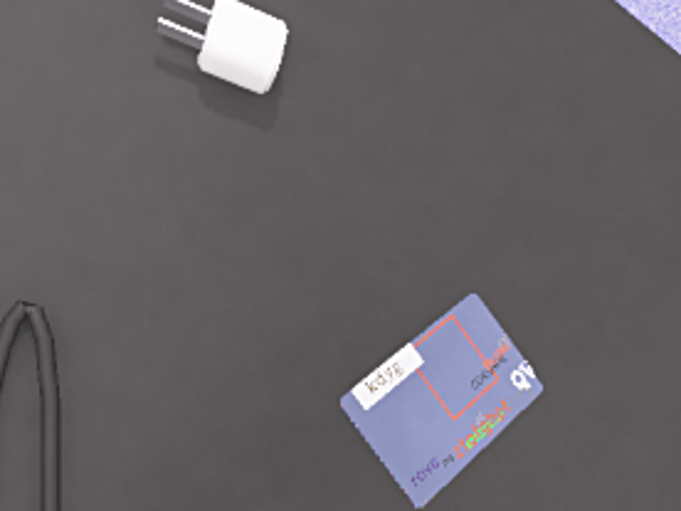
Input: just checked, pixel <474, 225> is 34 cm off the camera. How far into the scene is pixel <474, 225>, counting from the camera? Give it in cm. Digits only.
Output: 34
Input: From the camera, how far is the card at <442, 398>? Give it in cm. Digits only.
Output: 29.8
